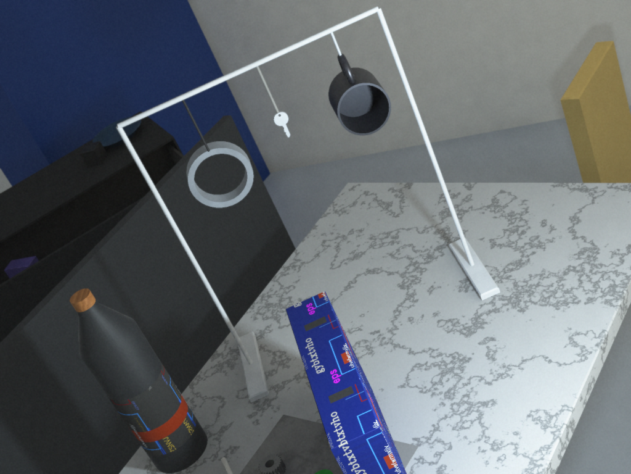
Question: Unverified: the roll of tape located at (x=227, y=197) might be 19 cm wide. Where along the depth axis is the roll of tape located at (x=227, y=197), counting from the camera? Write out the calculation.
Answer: Physical size ≈ 9.4 cm
Edge pixels: (187, 174), (252, 174)
Size in pixels = 252 − 187 = 65 px
Focal length ≈ 970 px
Depth = focal length × physical size / size in pixels = 970 × 9.4 / 65 = 140.3 cm
